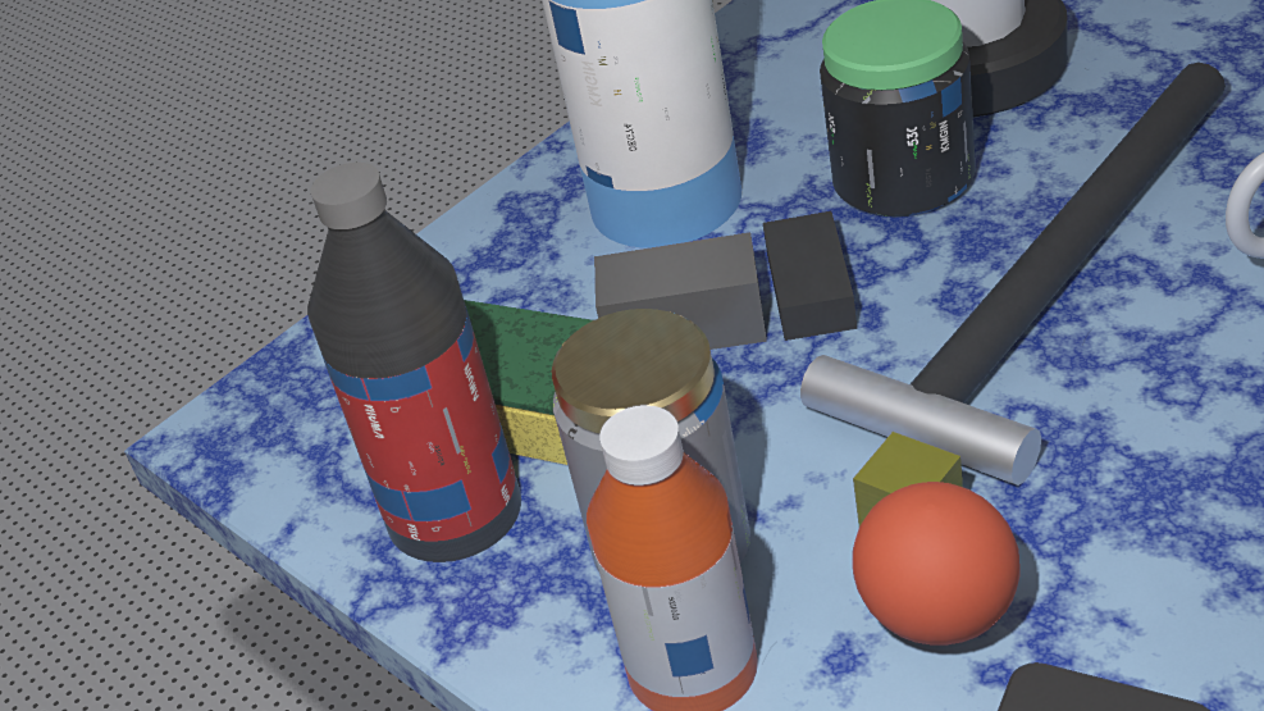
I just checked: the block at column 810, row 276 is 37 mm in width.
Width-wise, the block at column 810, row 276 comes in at 37 mm.
